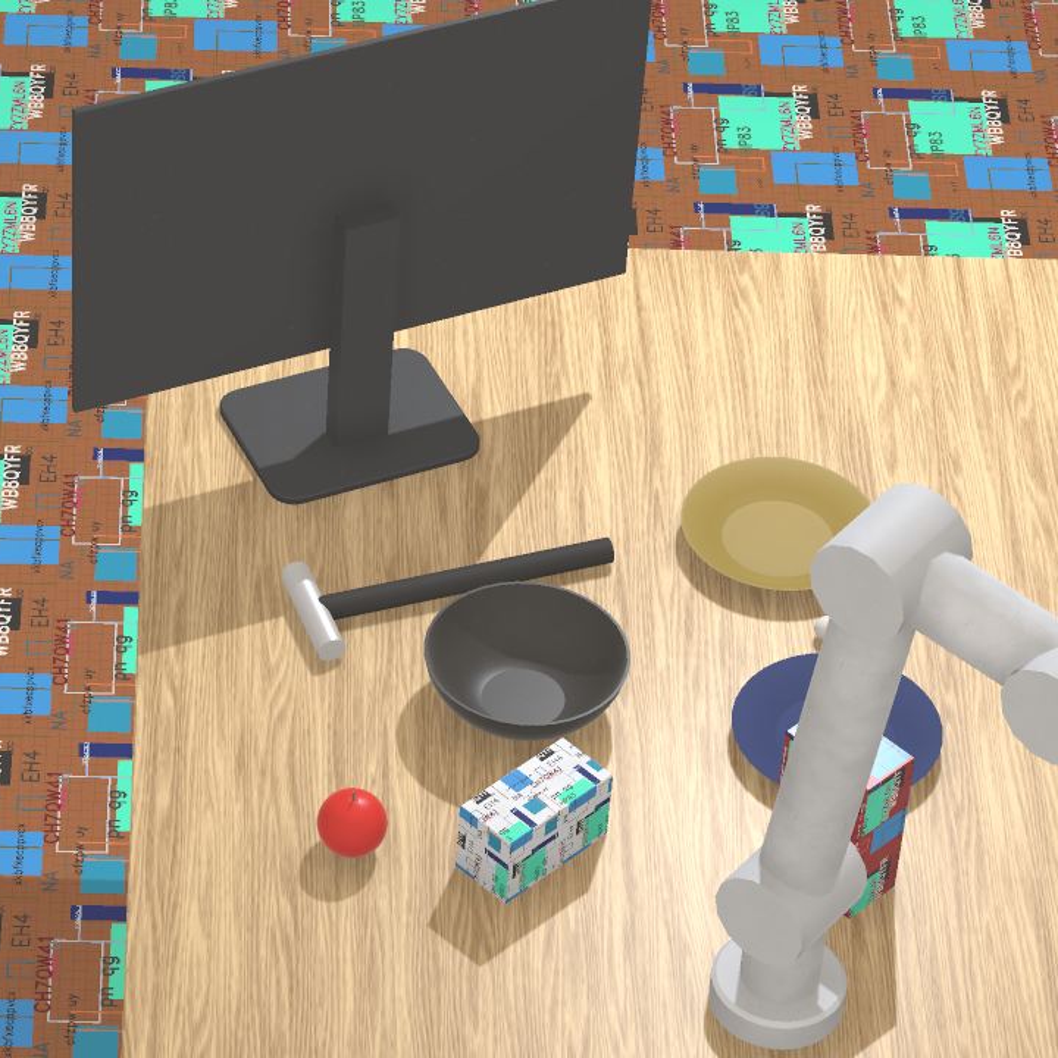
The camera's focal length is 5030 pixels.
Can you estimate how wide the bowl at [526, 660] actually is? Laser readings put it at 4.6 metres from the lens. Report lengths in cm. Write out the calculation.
Distance = 460.0 cm (given)
Edge pixels: (426, 661), (629, 661)
Span in the image = 629 - 426 = 203 px
Physical span = distance * span in the image / focal length = 460.0 * 203 / 5030 = 18.6 cm
